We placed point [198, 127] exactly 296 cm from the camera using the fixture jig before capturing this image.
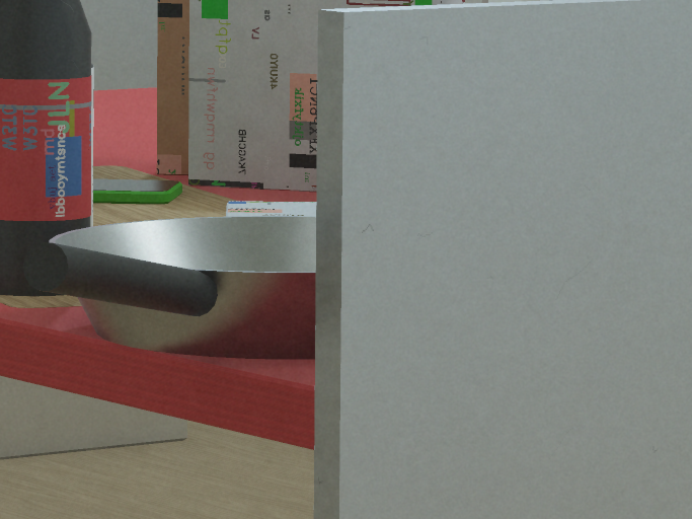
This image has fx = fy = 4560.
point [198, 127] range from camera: 296 cm
